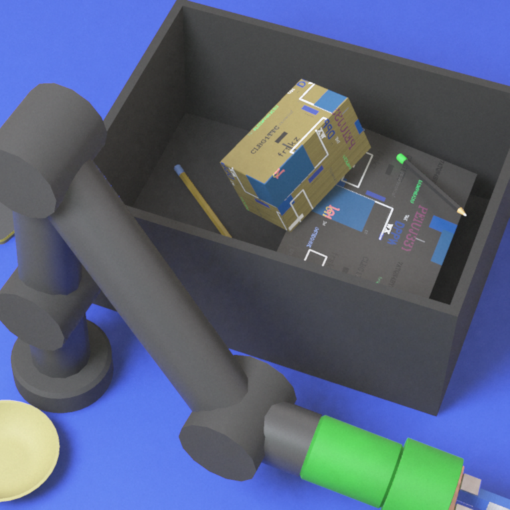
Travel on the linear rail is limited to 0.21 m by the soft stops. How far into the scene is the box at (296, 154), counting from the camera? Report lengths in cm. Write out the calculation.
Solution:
Real size ~ 10.0 cm
Endpoints: (262, 119), (332, 187)
Size in pixels = sqrt((332 - 262)**2 + (187 - 119)**2) = 98 px
Focal length ~ 1500 px
Depth = focal length * real size / size in pixels = 1500 * 10.0 / 98 = 153.1 cm
